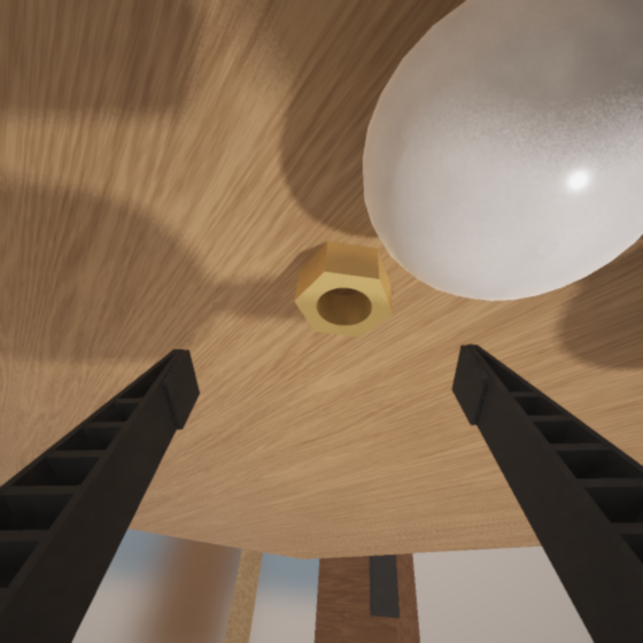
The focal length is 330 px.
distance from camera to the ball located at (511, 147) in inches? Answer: 1.8
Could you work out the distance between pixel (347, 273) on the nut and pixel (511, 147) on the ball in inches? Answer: 2.7
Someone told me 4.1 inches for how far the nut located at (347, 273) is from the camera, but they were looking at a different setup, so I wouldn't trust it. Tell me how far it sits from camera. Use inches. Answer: 4.4
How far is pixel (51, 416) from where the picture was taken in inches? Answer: 10.6
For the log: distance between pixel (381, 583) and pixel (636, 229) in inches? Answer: 98.6
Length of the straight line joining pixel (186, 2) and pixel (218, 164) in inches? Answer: 1.4
